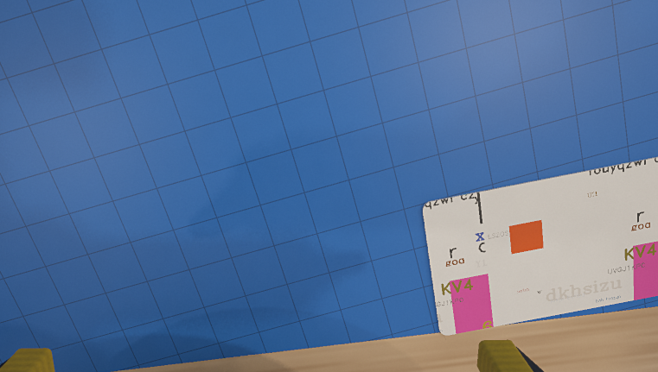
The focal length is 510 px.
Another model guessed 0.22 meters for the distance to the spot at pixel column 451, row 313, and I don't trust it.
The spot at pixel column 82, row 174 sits 0.166 meters from the camera.
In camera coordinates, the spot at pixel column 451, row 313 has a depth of 0.189 meters.
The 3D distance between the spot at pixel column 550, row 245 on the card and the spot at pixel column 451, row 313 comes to 0.043 meters.
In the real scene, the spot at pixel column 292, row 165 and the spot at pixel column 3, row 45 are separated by 0.097 meters, point to point.
